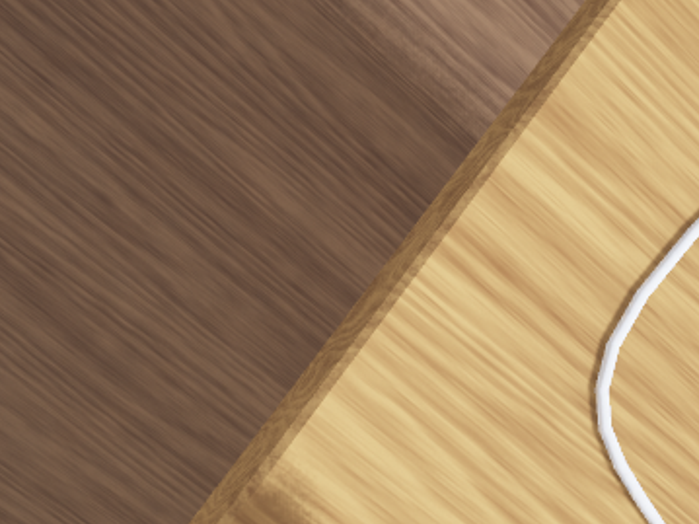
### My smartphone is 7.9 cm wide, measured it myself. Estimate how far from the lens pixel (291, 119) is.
112.7 cm

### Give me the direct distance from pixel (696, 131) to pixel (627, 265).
4.2 cm

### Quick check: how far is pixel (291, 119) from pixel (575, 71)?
92 cm

